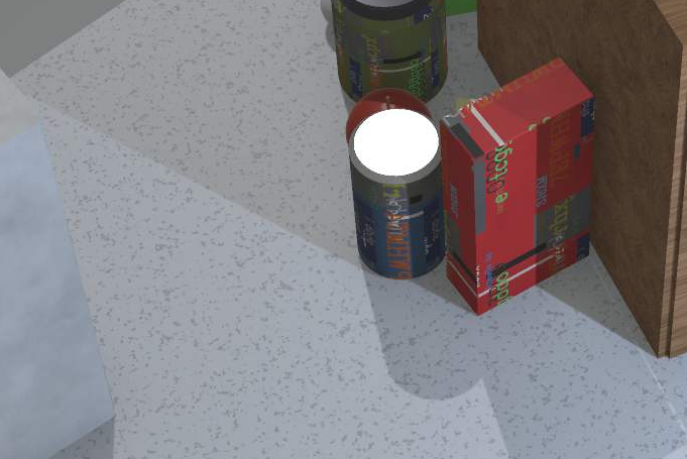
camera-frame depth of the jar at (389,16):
173 centimeters
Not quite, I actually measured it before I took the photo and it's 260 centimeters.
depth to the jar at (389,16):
260 centimeters
